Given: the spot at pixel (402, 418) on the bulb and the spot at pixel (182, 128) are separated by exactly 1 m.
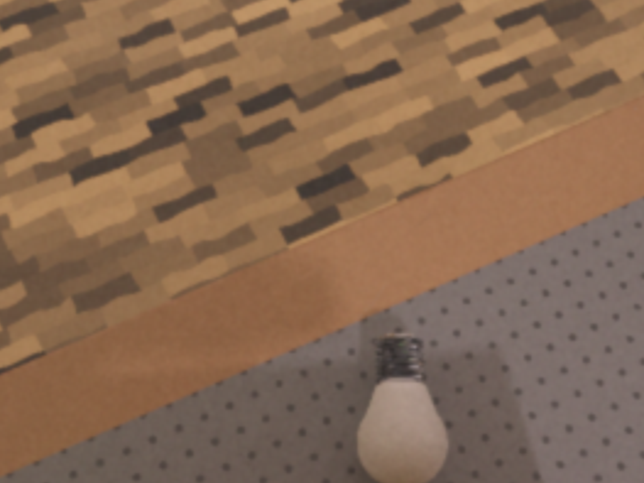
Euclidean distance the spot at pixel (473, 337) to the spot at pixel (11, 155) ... 1.005 m
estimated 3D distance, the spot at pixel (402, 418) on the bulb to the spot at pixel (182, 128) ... 1 m
